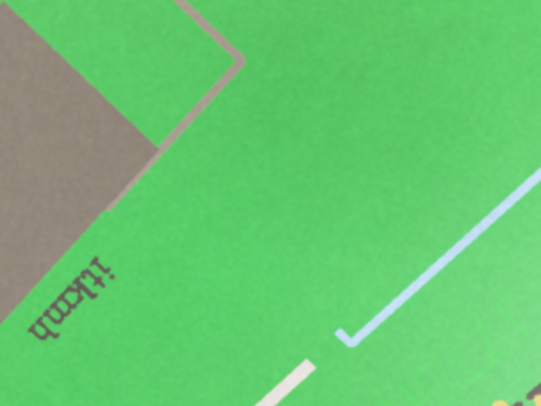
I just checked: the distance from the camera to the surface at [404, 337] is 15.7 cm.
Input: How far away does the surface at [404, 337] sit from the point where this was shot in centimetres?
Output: 15.7
